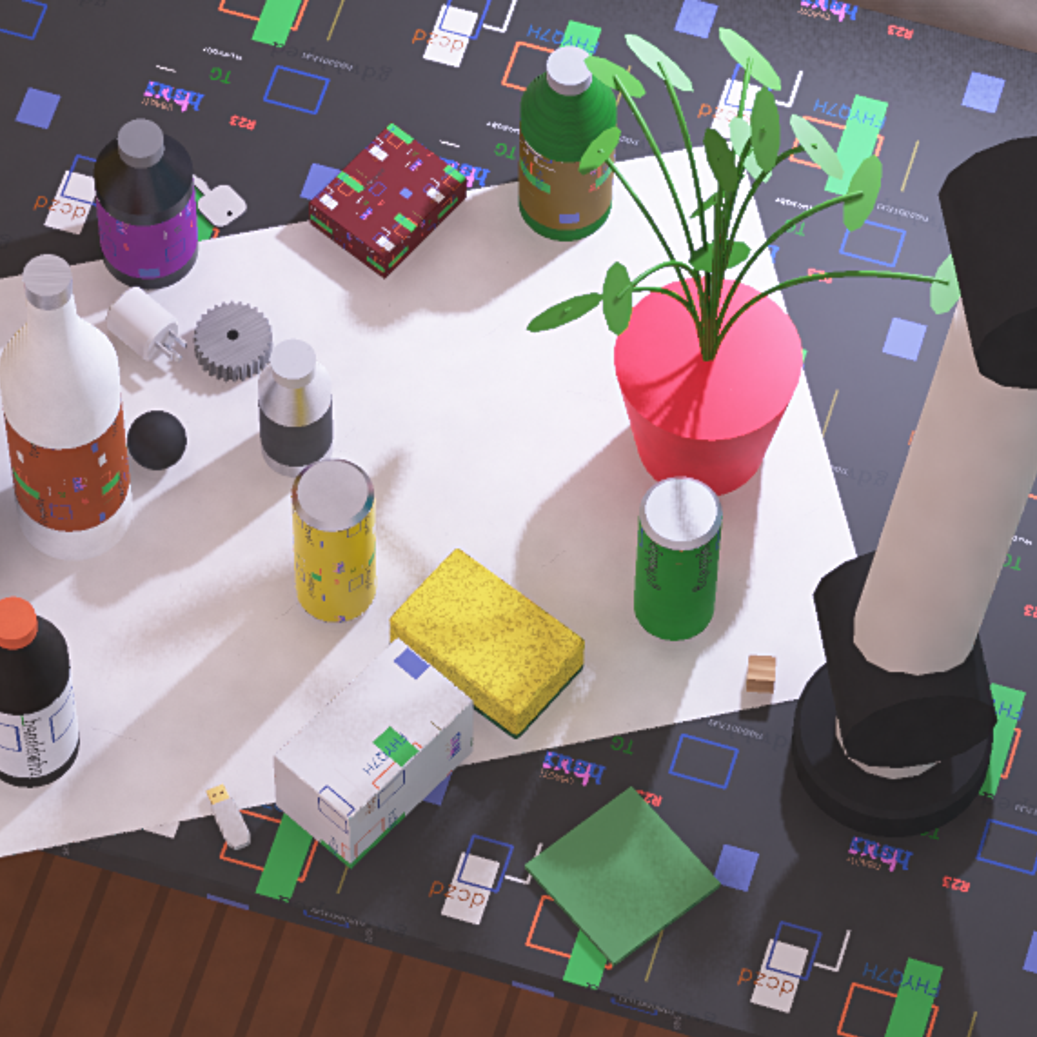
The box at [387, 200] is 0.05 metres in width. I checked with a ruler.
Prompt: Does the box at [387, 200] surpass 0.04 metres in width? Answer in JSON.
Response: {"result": true}

